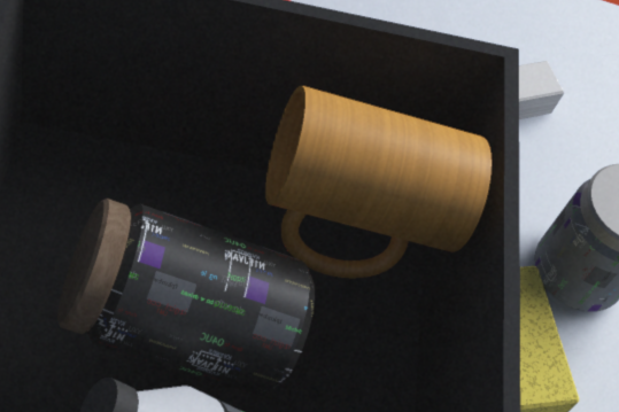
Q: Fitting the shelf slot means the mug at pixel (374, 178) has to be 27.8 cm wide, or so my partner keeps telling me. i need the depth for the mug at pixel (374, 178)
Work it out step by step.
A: True size ≈ 12.1 cm
Edges: (269, 167), (475, 225)
Apparent size = √((475 − 269)² + (225 − 167)²) = 214 px
Focal length ≈ 1220 px
Depth = focal length × true size / apparent size = 1220 × 12.1 / 214 = 69.0 cm
